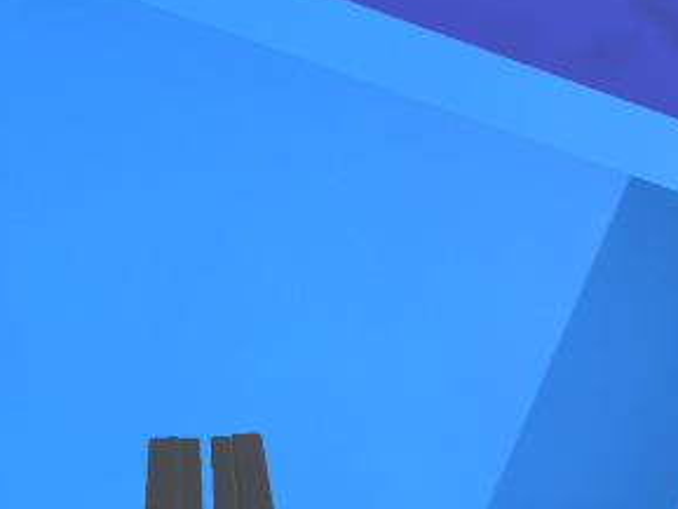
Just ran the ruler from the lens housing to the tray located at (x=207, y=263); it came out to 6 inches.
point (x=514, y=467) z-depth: 6 inches
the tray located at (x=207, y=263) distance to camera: 6 inches
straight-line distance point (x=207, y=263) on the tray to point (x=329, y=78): 1 inch
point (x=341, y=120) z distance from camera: 6 inches
